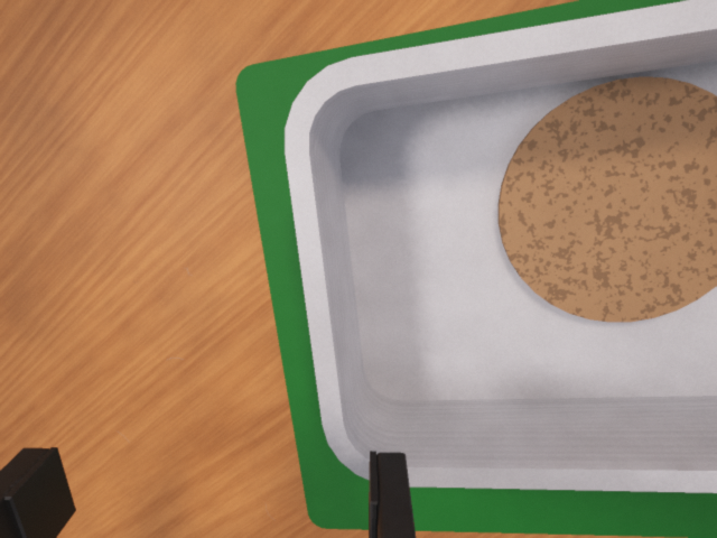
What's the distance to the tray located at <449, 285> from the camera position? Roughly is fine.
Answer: ~17 cm
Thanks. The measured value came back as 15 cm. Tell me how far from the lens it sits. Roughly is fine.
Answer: 15 cm
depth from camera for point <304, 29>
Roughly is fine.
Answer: ~15 cm
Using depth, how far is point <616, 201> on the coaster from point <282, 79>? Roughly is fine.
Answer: ~12 cm
